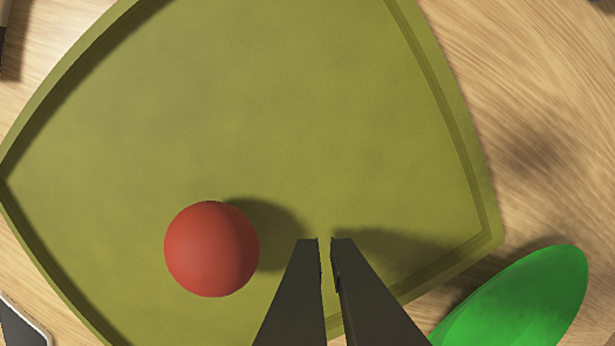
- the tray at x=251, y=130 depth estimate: 12.1 centimeters
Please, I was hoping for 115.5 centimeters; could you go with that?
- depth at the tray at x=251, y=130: 12.1 centimeters
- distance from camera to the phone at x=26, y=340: 15.5 centimeters
